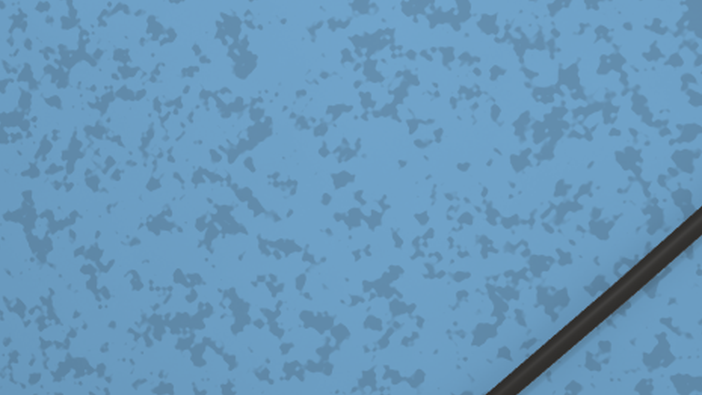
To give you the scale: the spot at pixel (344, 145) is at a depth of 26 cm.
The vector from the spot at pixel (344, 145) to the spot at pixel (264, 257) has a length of 5.7 cm.
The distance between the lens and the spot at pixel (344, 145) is 26 cm.
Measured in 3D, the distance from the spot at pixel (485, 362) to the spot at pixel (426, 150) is 8.7 cm.
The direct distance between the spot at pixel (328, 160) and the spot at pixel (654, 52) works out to 13.2 cm.
